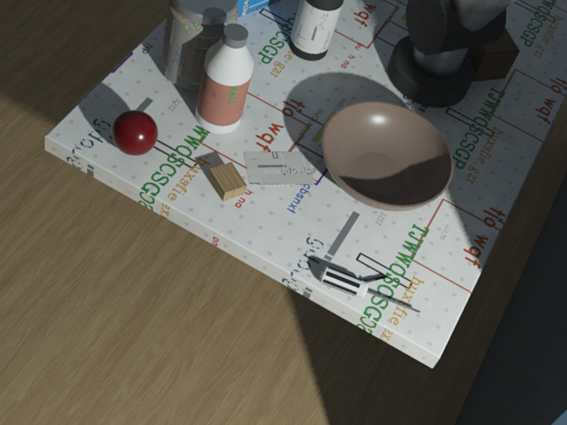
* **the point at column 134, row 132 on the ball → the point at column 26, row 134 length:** 100.4 centimetres
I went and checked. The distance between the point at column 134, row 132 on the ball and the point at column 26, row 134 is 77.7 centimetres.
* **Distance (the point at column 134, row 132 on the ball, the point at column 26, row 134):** 77.7 centimetres
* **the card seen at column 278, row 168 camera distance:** 95 centimetres
